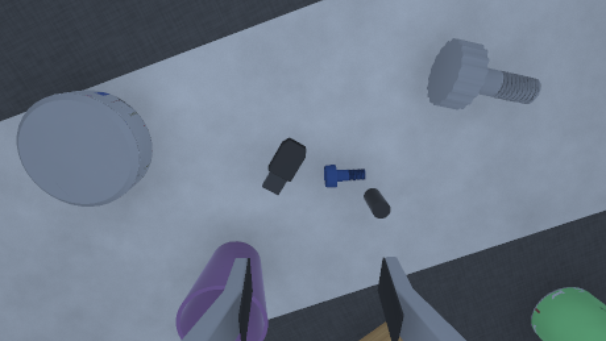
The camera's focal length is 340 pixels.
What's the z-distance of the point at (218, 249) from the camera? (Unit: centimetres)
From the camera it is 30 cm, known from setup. 30
